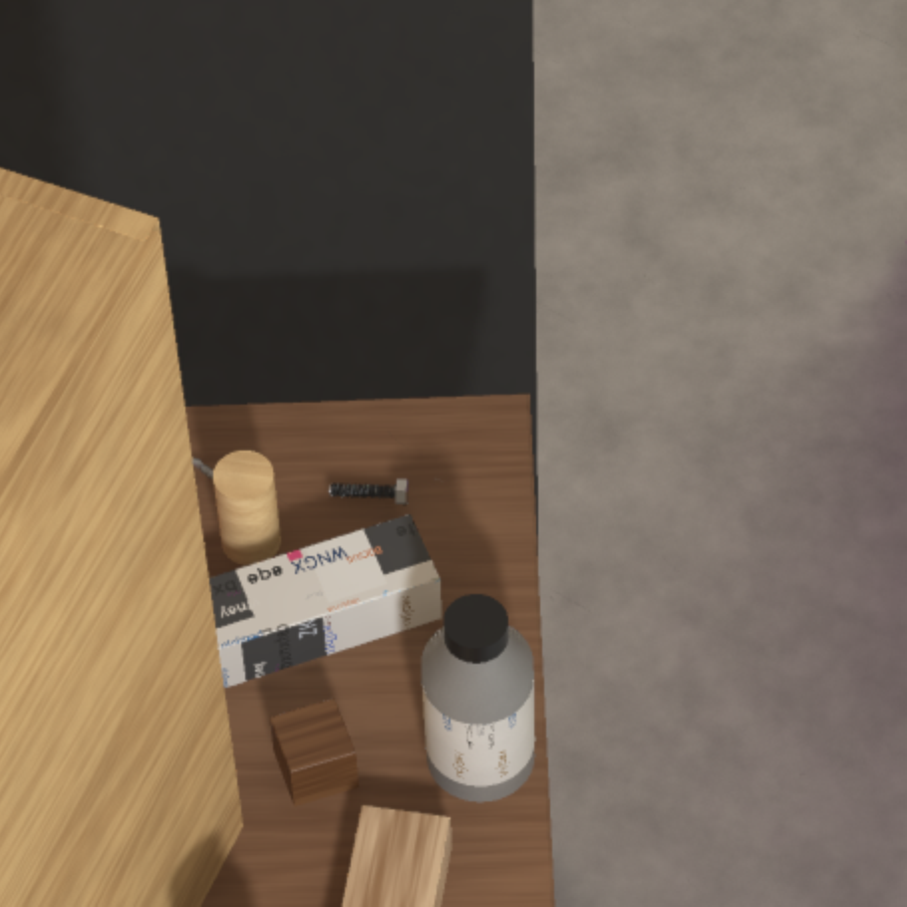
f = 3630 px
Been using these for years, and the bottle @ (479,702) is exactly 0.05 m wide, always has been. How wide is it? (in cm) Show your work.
True span = 5.0 cm (your figure)
Answer: 5.0 cm
